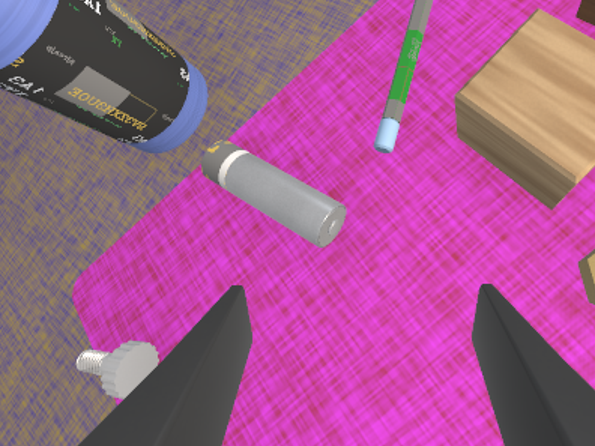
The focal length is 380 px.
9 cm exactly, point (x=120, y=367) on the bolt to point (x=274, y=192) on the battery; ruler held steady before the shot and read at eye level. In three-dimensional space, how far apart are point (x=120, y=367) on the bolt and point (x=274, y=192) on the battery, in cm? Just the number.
9
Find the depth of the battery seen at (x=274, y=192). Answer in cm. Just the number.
15
